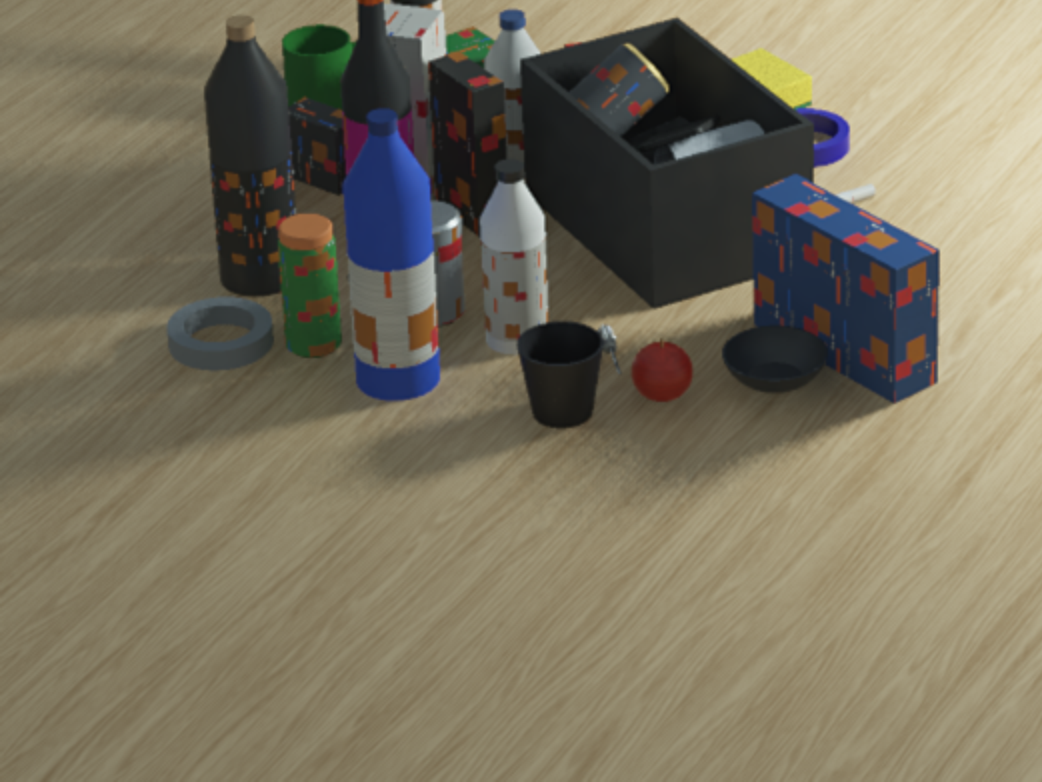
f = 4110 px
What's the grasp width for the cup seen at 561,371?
7 cm.
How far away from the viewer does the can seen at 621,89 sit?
451 cm.
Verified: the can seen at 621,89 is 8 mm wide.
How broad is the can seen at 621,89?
Roughly 8 cm. The 8 mm figure must have the wrong number or unit.
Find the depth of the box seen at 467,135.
449 cm.
